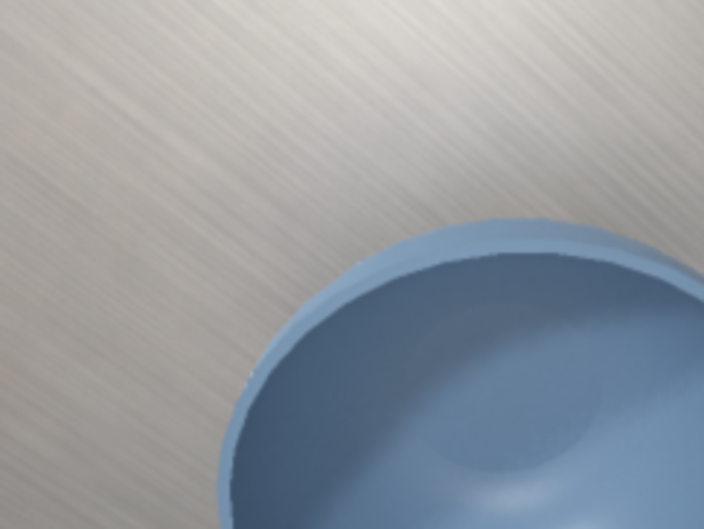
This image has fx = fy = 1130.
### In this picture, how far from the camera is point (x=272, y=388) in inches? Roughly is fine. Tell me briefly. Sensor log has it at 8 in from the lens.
Seen from the camera, point (x=272, y=388) lies at a depth of 8 in.

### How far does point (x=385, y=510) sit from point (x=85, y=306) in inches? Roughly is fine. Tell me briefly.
A straight line from point (x=85, y=306) to point (x=385, y=510) would be 3 in long.

